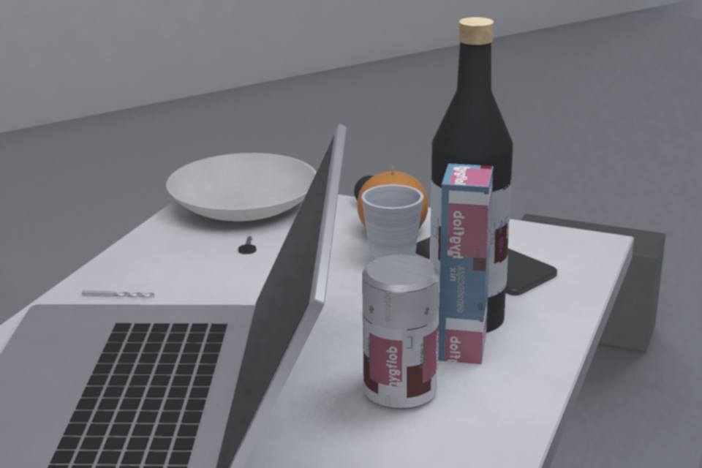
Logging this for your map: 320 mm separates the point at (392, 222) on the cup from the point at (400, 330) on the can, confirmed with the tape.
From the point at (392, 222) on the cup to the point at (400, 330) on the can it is 320 mm.
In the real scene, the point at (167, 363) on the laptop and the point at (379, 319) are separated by 273 mm, point to point.
